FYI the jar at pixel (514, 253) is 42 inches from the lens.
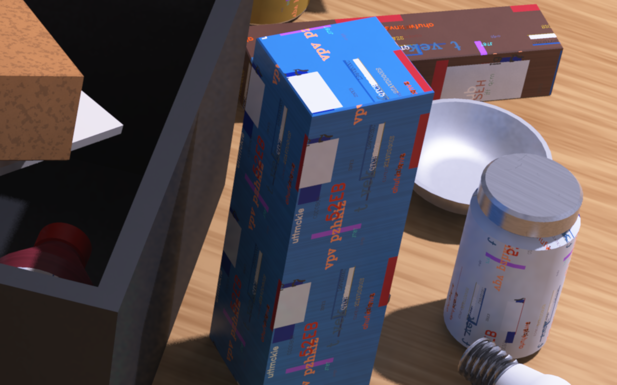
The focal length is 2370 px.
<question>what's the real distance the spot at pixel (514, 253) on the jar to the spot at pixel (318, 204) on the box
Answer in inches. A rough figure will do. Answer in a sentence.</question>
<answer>It comes to 5 inches.</answer>
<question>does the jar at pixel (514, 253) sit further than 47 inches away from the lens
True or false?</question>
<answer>false</answer>
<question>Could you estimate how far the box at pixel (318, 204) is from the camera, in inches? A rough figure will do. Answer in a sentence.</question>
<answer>It's 39 inches away.</answer>
